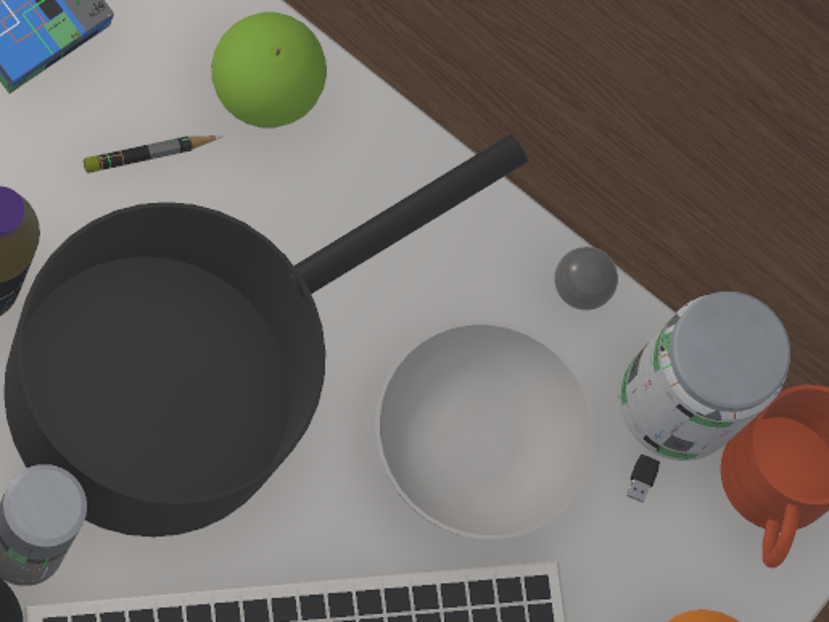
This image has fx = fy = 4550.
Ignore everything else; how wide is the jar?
0.08 metres

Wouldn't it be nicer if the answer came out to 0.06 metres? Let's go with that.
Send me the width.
0.08 metres

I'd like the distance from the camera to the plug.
3.05 metres

